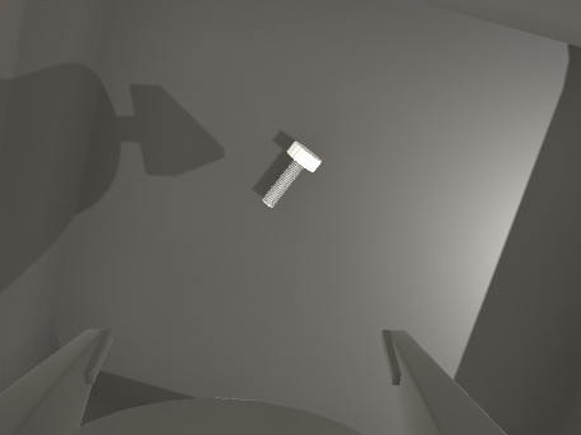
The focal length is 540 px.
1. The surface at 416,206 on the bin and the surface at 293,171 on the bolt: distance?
About 58 millimetres
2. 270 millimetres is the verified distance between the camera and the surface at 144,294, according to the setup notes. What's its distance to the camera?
270 millimetres
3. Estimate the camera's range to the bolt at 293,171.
About 241 millimetres
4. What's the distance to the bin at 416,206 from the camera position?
About 252 millimetres
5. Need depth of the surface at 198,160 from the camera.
About 252 millimetres
